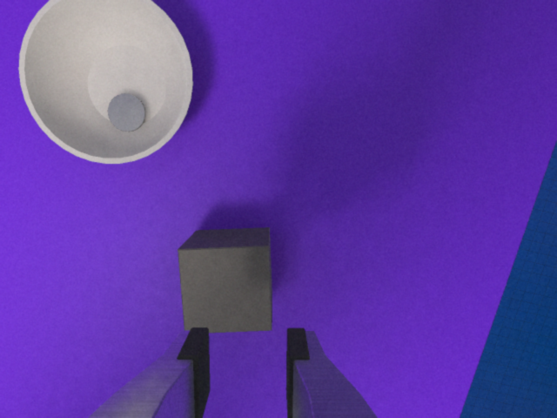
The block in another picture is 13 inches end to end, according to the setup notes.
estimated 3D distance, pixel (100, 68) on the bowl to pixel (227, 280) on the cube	6 inches
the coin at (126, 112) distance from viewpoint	9 inches
